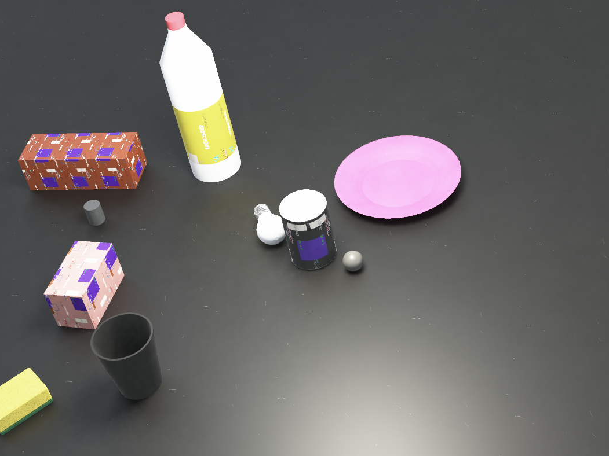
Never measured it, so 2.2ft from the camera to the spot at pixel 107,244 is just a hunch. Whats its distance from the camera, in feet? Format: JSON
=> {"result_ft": 6}
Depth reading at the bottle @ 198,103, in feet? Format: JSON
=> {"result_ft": 6.3}
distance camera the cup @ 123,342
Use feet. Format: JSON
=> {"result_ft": 5.5}
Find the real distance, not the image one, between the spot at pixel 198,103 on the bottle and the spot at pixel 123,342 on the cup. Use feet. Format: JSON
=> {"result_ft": 1.4}
